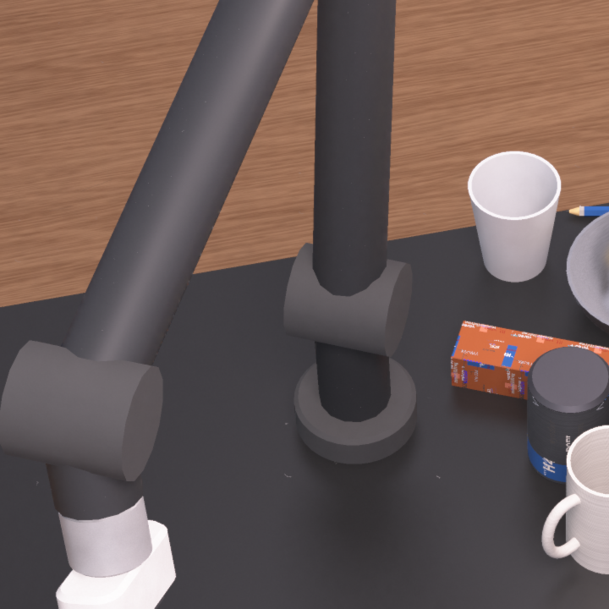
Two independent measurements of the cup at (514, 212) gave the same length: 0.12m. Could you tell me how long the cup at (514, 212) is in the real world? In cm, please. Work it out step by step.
Real size ≈ 12.0 cm (as stated)
No estimate is needed, so the answer is 12.0 cm.
